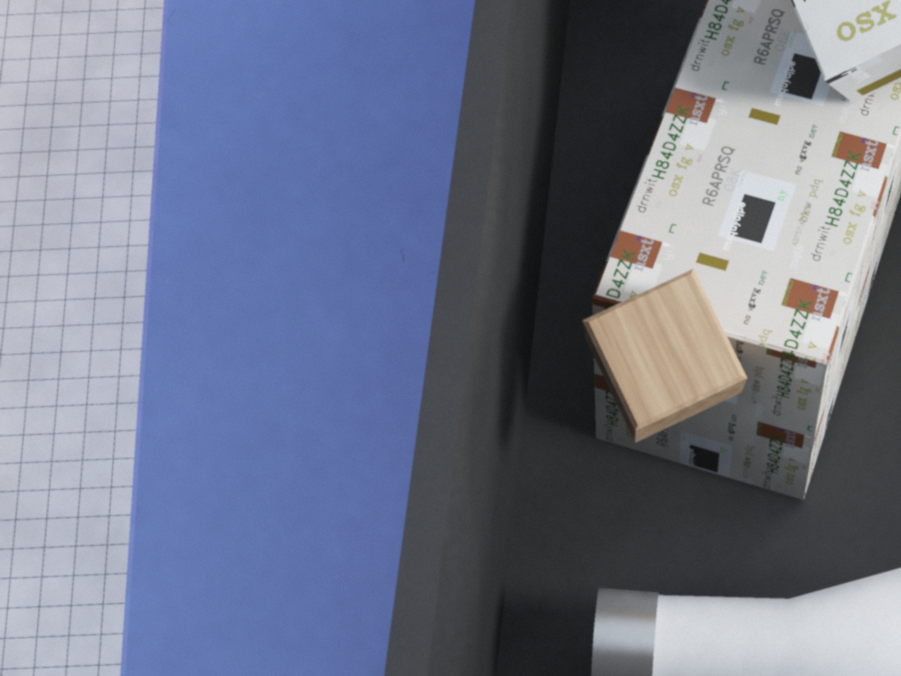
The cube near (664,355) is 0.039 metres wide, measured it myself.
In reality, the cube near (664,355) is 0.039 metres wide.
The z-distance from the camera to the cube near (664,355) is 0.663 metres.
